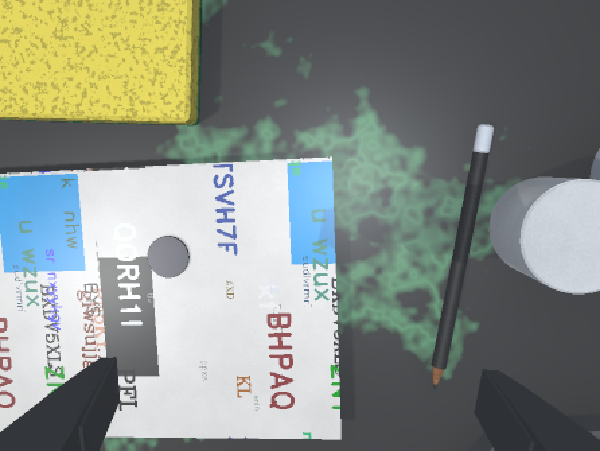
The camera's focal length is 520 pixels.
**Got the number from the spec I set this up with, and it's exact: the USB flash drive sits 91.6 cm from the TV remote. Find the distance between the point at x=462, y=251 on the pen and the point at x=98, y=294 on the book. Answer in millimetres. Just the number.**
185

